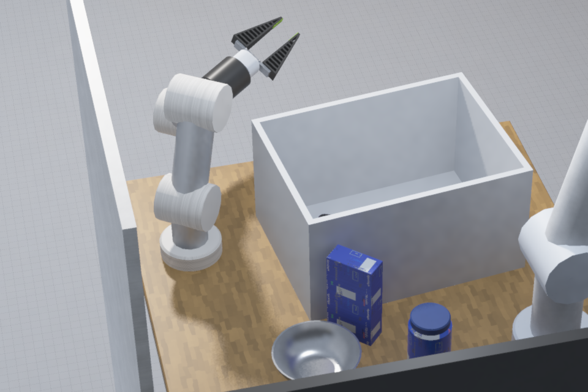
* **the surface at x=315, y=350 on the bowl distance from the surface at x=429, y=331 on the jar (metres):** 0.2
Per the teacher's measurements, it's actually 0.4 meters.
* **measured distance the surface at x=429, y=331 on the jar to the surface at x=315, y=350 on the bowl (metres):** 0.4
